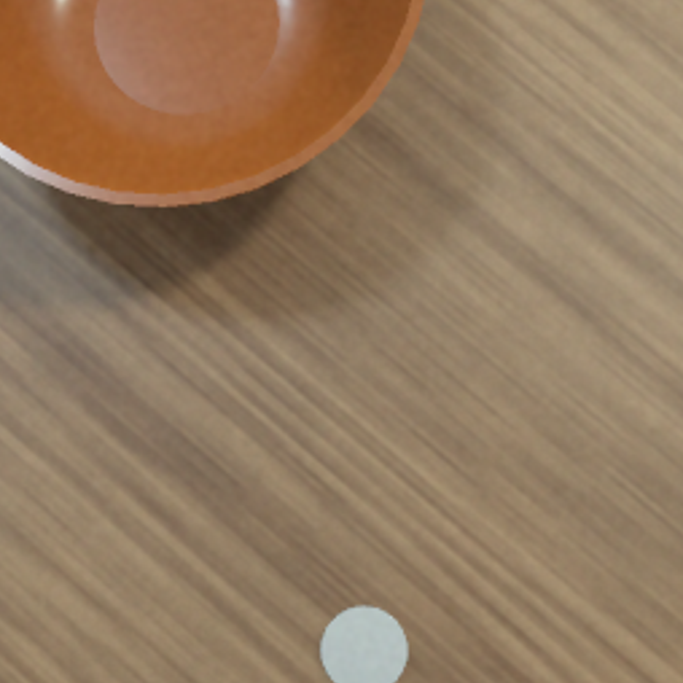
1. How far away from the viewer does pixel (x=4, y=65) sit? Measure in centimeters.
30.4 centimetres
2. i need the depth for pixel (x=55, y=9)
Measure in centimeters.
32.1 centimetres
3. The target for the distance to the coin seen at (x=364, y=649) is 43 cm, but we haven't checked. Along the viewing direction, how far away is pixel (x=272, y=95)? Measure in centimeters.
31.8 centimetres
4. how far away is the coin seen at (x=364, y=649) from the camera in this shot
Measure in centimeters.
29.3 centimetres
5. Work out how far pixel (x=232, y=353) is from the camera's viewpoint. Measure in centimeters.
31 centimetres
